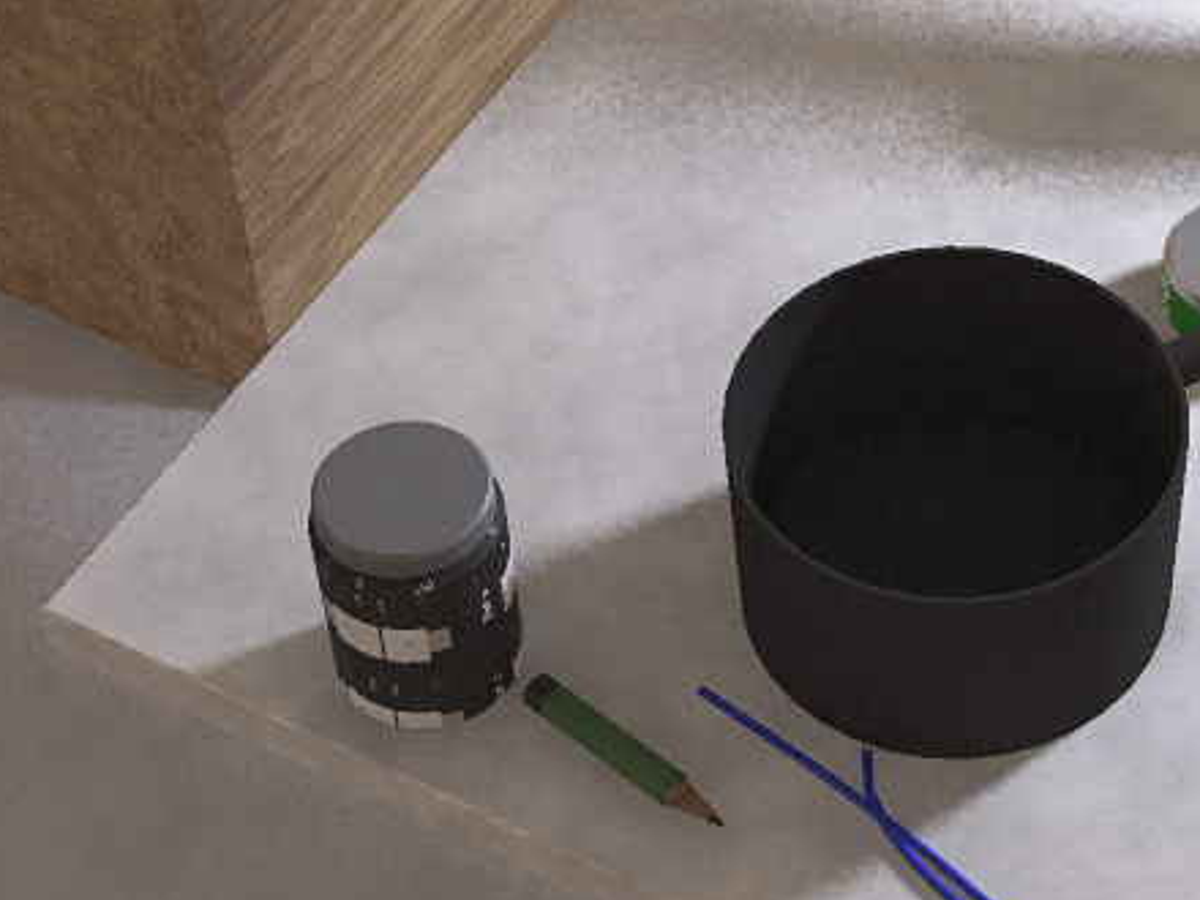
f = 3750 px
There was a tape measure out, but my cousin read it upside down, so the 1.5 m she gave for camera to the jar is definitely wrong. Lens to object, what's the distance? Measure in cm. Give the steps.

Actual span ≈ 8.0 cm
Edge pixels: (320, 590), (511, 558)
Span in the image = √((511 - 320)² + (590 - 558)²) = 194 px
Distance = focal length × actual span / span in the image = 3750 × 8.0 / 194 = 154.6 cm
